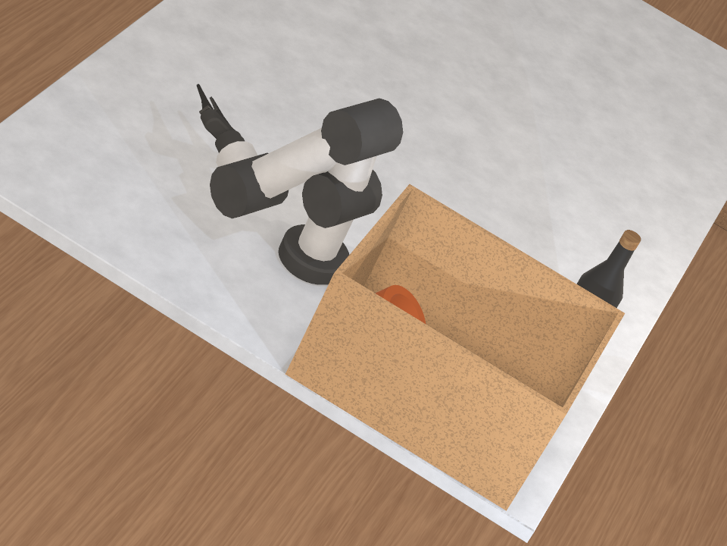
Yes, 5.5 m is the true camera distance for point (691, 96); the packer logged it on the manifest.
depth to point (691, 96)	5.5 m
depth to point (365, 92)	4.9 m
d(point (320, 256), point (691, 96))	1.6 m
